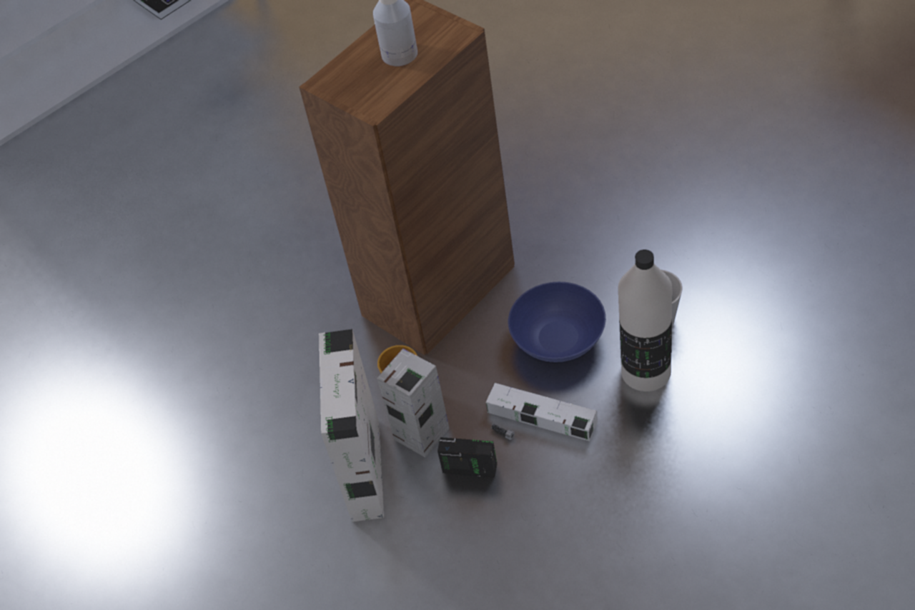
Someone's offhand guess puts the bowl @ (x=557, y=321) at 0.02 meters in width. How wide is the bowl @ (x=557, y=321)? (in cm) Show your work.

Distance from the camera ≈ 249.3 cm
Edges: (508, 321), (605, 321)
Span in pixels = 605 - 508 = 97 px
Focal length ≈ 1390 px
Actual span = distance from the camera * span in pixels / focal length = 249.3 * 97 / 1390 = 17.4 cm
